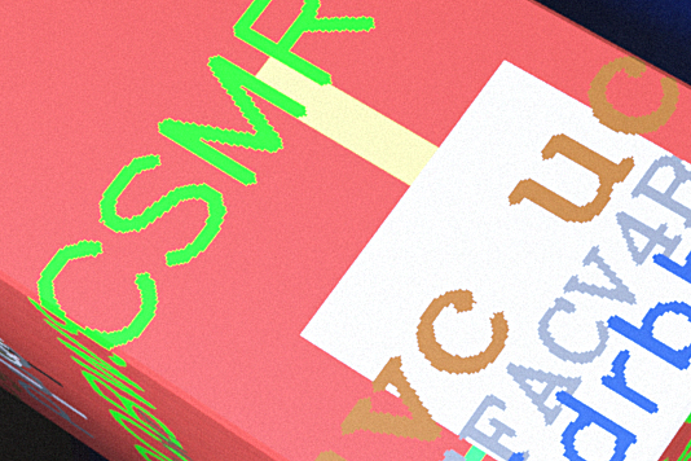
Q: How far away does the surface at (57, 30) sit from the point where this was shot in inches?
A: The camera is 13 in from the surface at (57, 30).
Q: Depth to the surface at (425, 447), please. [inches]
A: It's about 12 in away.
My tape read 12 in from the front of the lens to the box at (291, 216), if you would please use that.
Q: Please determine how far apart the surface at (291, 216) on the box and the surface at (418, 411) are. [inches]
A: Straight line: 1 in.
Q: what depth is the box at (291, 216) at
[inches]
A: The stated value is 12 in.
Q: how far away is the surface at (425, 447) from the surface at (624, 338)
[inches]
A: I get 1 in.
